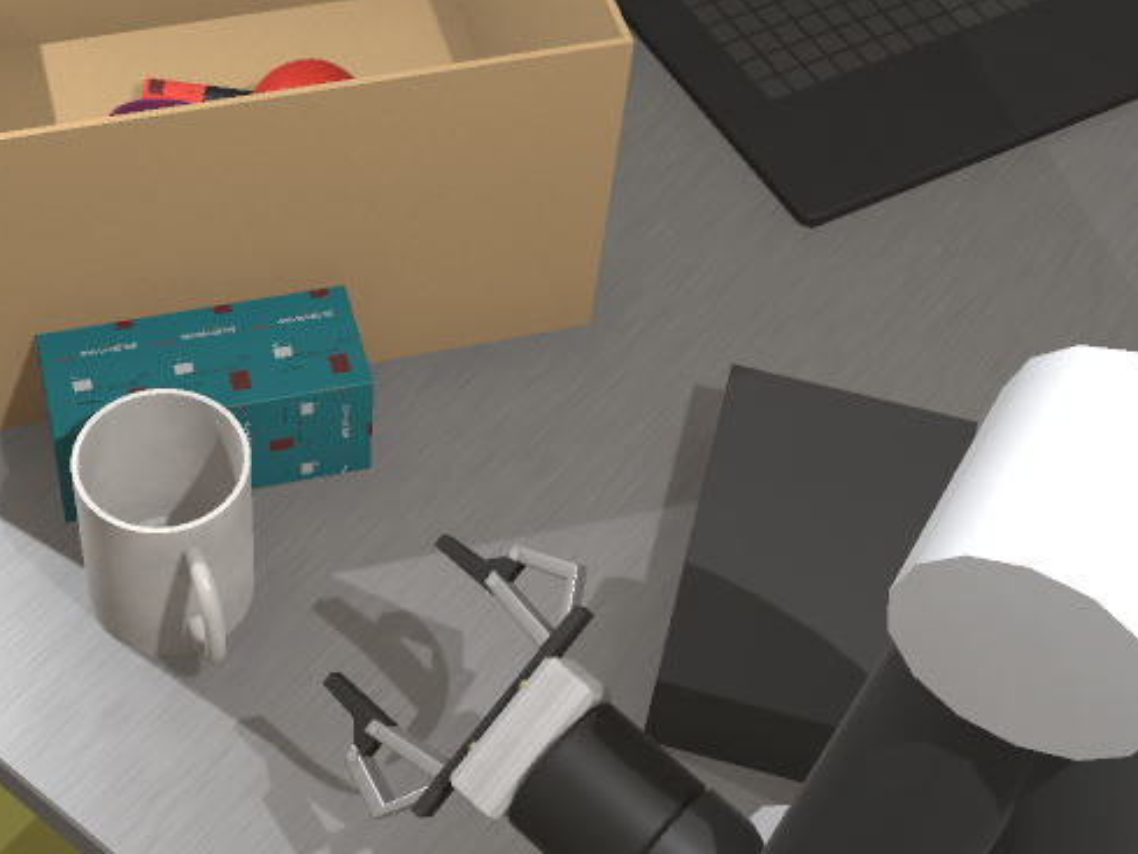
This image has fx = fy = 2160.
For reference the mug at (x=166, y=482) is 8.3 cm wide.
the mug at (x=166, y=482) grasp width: 8.3 cm
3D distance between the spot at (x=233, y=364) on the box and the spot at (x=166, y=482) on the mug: 7.1 cm
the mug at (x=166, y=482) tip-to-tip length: 13.5 cm
